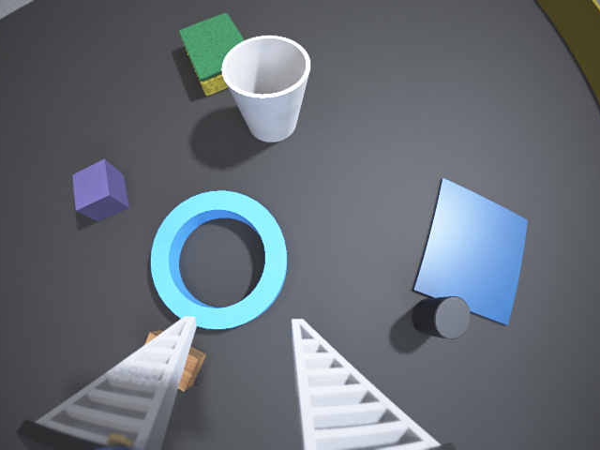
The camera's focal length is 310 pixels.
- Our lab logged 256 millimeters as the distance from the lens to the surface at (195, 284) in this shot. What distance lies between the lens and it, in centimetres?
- 25.6 centimetres
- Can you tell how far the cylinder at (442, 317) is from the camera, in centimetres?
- 20.9 centimetres
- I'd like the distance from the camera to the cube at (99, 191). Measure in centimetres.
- 23.5 centimetres
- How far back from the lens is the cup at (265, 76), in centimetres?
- 26.4 centimetres
